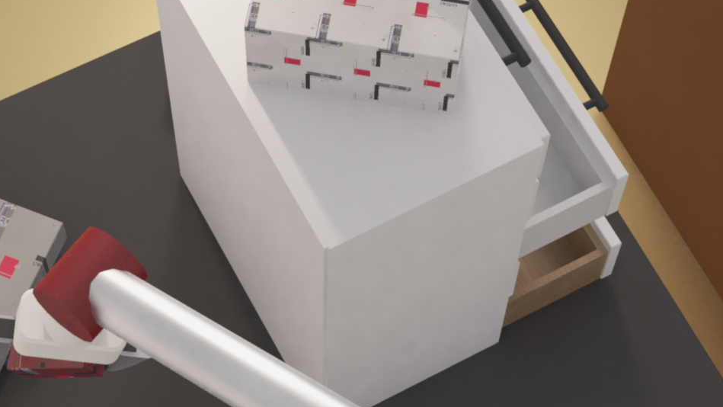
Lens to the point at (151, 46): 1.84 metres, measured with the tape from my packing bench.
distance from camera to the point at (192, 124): 1.61 metres.
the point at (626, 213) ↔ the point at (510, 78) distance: 1.13 metres.
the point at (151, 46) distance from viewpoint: 1.84 metres.
